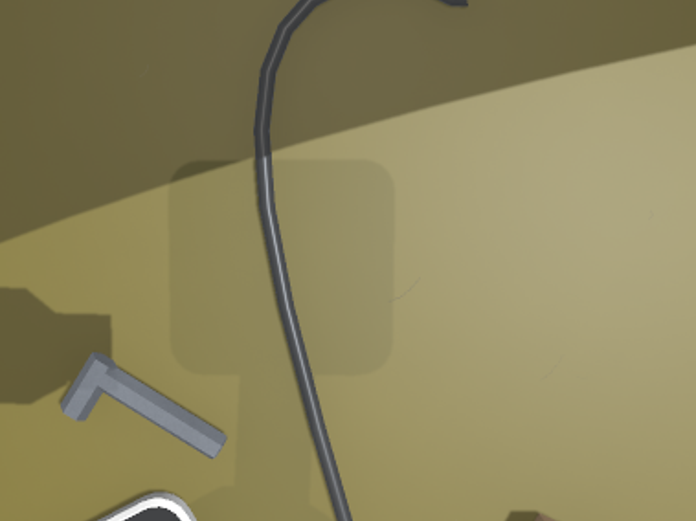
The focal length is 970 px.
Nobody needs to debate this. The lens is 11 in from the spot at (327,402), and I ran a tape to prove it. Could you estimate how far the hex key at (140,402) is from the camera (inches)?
10.7
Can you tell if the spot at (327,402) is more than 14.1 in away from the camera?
no
